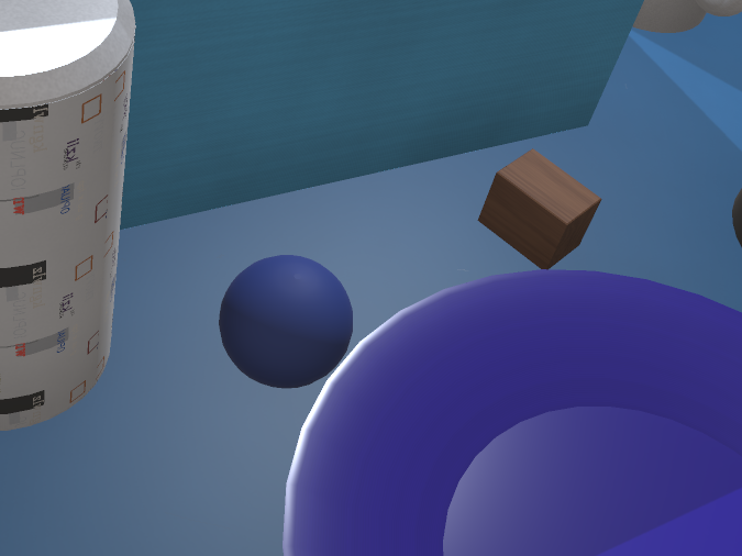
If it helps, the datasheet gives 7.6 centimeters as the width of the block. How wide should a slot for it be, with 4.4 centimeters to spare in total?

12 centimeters

